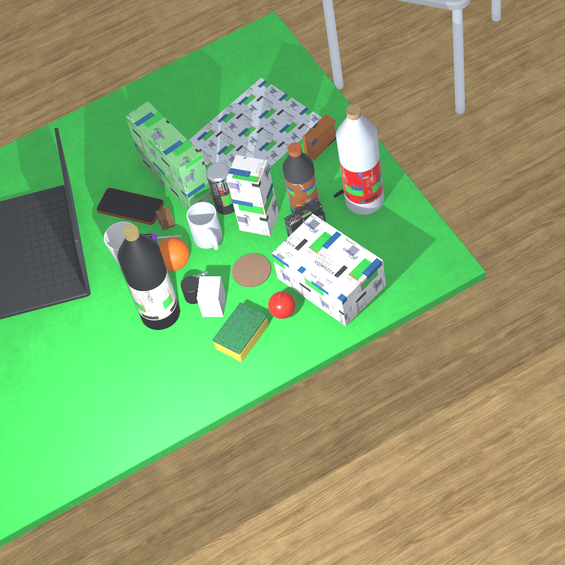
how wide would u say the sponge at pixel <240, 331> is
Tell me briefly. Something like 0.08 m.
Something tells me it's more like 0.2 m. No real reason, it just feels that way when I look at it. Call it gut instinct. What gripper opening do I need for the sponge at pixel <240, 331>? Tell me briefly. 0.08 m wide.
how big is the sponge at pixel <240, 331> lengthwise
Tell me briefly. It's 0.11 m long.
